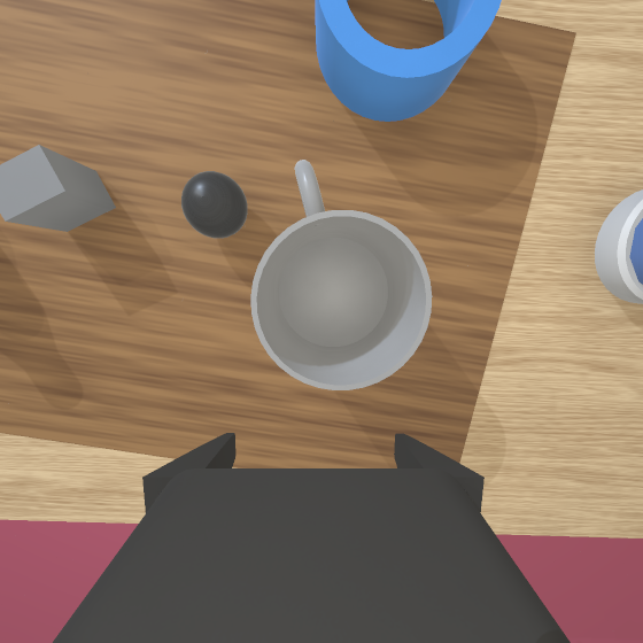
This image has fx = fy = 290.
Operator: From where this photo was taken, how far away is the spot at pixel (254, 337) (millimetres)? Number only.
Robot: 237
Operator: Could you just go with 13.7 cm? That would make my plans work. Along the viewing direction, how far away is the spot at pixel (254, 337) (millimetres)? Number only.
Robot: 237
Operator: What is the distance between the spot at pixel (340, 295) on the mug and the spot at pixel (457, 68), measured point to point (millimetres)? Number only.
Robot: 157
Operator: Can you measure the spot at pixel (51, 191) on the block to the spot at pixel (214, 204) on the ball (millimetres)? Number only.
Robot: 97
